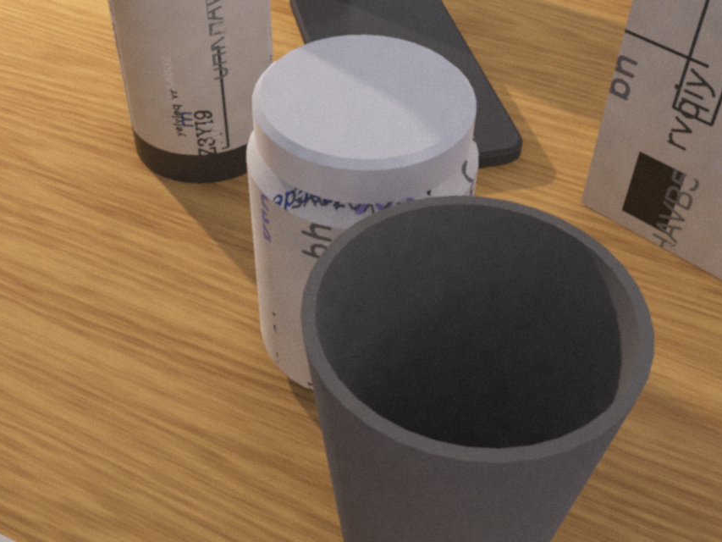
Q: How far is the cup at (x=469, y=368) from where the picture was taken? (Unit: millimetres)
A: about 251 mm
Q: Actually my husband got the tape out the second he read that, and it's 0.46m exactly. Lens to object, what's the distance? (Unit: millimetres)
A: 460 mm
